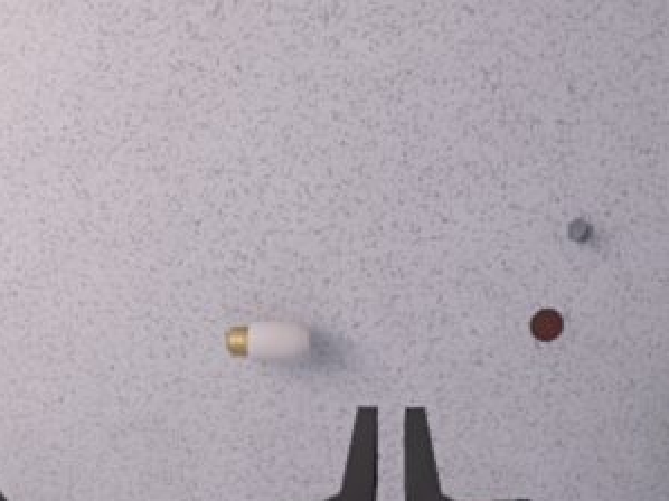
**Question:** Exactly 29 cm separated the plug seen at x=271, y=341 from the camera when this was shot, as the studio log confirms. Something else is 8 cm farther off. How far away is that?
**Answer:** That comes to 37 cm.

